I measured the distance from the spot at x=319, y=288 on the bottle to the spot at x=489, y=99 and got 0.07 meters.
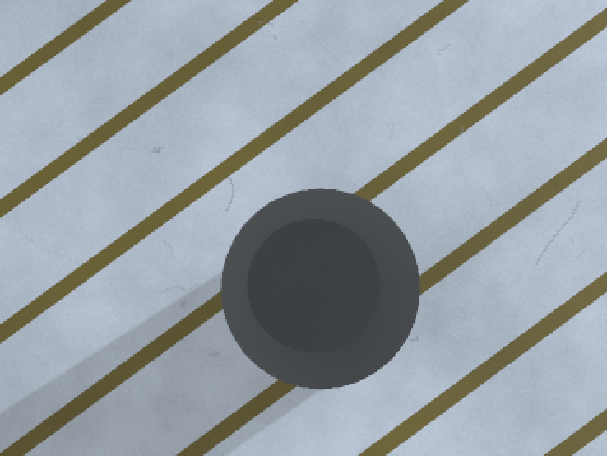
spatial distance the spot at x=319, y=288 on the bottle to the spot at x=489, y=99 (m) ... 0.07
